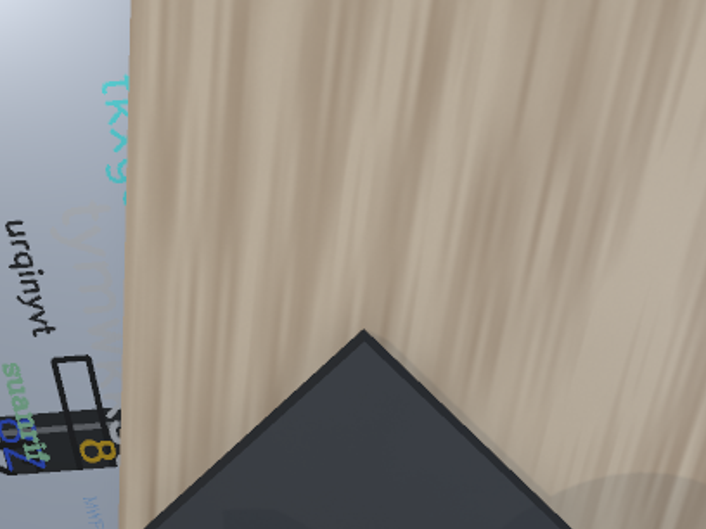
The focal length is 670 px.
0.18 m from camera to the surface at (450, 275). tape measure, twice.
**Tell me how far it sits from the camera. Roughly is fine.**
0.18 m

